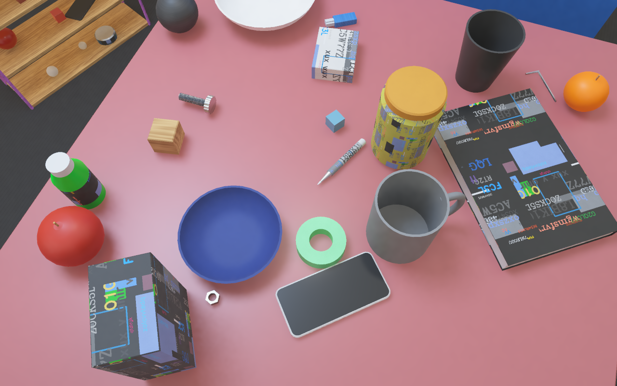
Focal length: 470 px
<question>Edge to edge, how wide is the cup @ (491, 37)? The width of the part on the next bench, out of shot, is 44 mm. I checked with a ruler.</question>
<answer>77 mm</answer>
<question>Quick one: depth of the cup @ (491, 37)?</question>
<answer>735 mm</answer>
